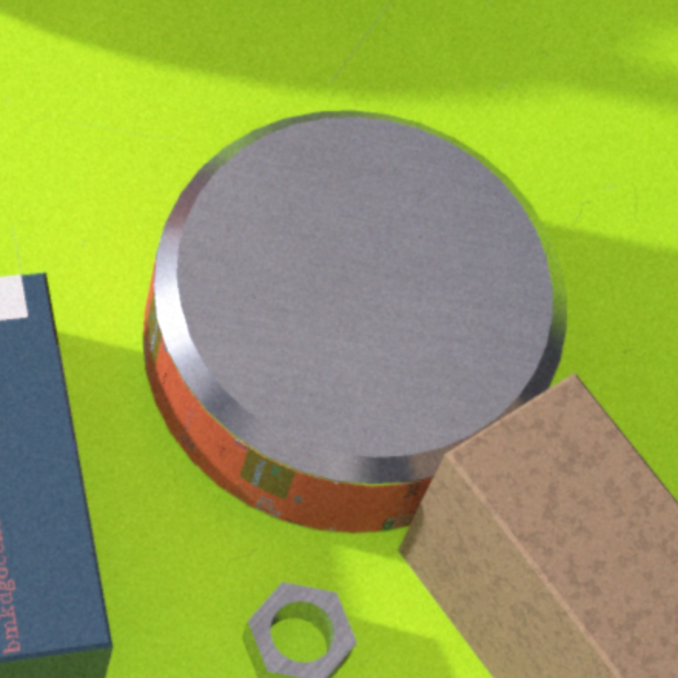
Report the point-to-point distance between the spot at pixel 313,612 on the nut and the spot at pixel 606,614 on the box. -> Approx. 2.7in.
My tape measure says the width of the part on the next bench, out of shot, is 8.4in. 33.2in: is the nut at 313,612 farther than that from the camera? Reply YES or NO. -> NO.
